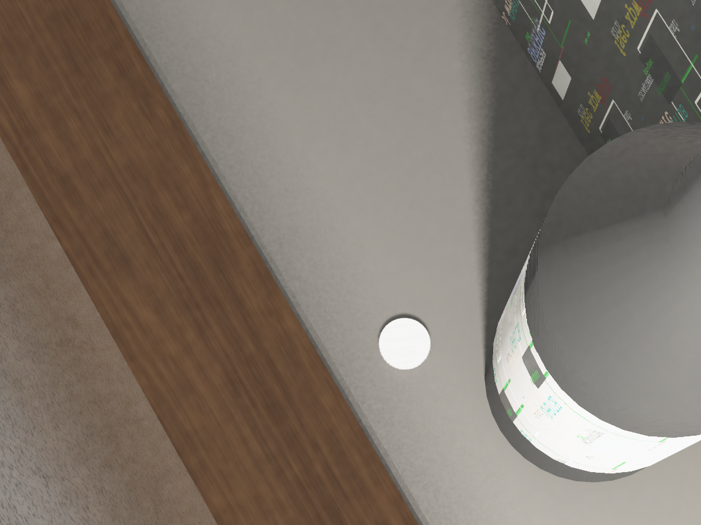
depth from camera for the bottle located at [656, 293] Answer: 34.9 centimetres
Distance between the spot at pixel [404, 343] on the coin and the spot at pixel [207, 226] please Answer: 75.4 centimetres
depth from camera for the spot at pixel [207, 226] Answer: 131.2 centimetres
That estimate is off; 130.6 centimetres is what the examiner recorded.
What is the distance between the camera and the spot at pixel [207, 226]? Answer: 130.6 centimetres
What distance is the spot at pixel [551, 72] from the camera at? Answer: 57.4 centimetres
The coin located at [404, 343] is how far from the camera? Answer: 57 centimetres
